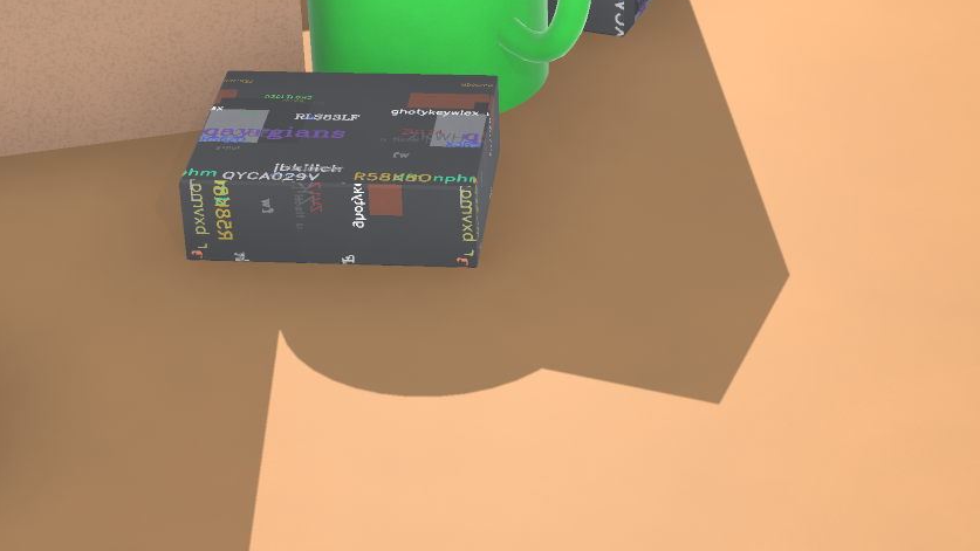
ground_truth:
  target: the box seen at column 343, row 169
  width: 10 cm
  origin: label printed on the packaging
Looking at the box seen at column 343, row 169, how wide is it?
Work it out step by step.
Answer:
Physical size: about 10.0 cm (as stated)
No estimate is needed, so the answer is 10.0 cm.
